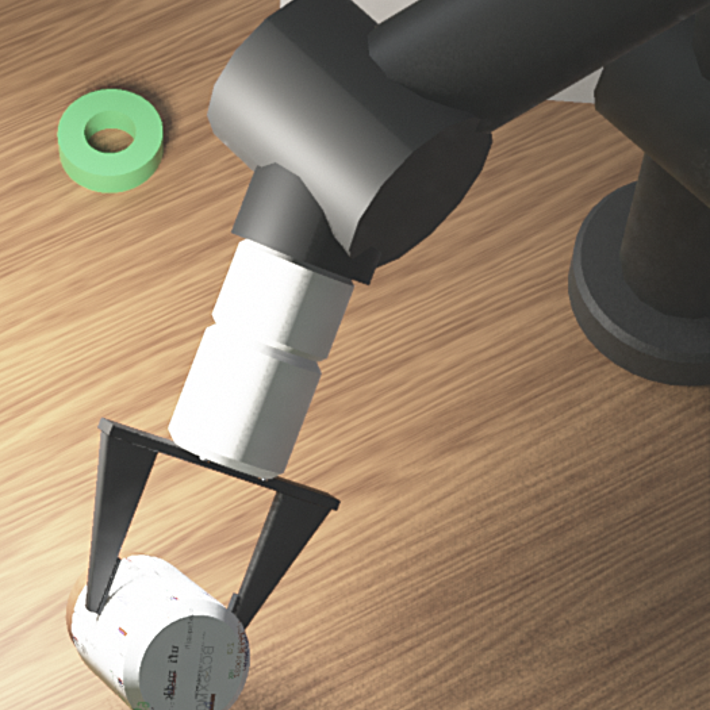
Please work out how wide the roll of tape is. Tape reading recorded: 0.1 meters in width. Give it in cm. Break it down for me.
Actual size ≈ 10.0 cm (as stated)
No estimate is needed, so the answer is 10.0 cm.
